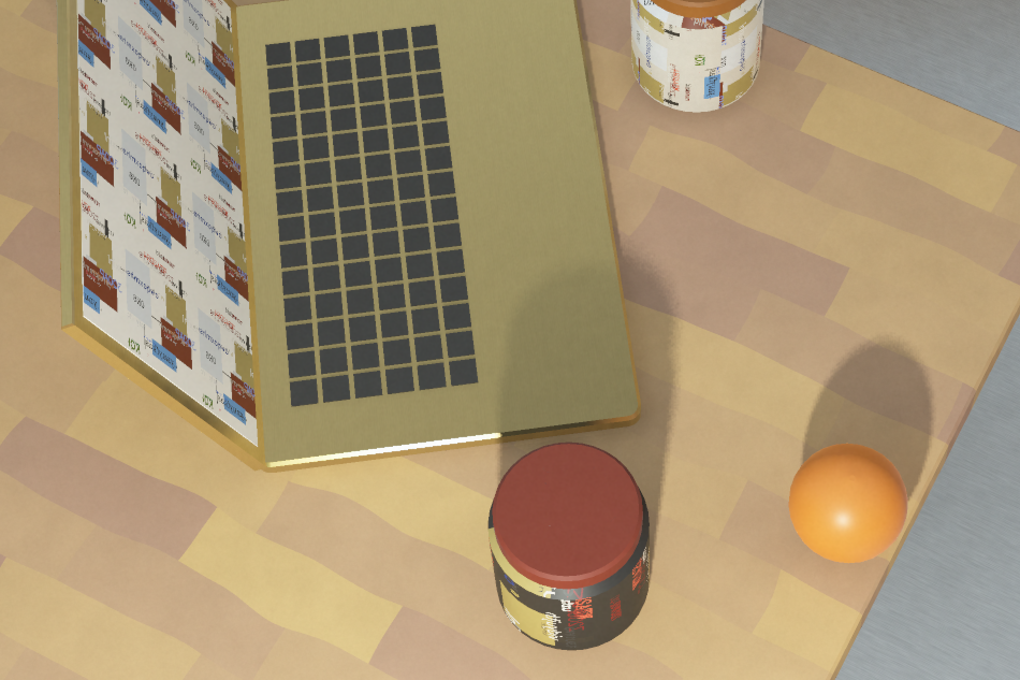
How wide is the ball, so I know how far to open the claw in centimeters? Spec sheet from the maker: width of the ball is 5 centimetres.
5 centimetres.
